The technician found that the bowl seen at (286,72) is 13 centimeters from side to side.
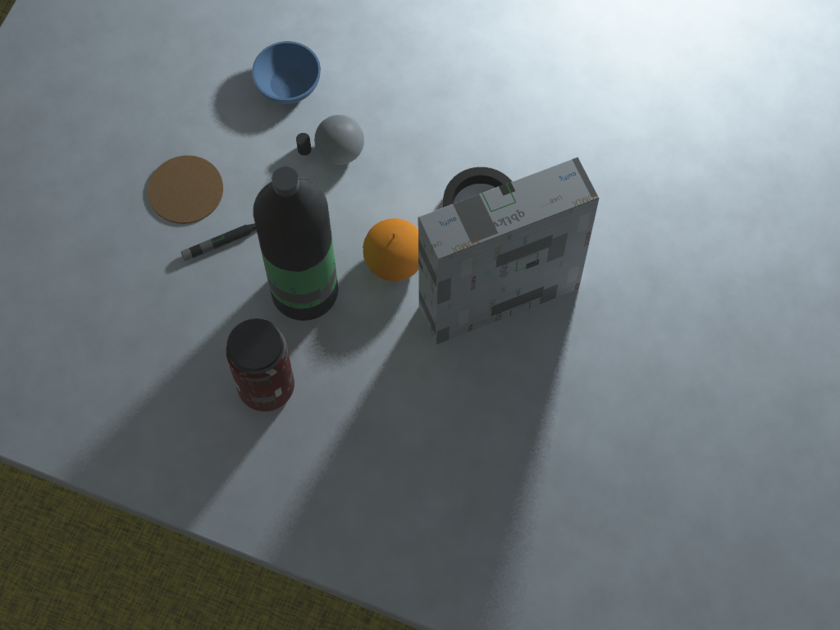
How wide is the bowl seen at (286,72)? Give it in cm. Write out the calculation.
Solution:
Physical span = 13.0 cm (as stated)
So the width is 13.0 cm.
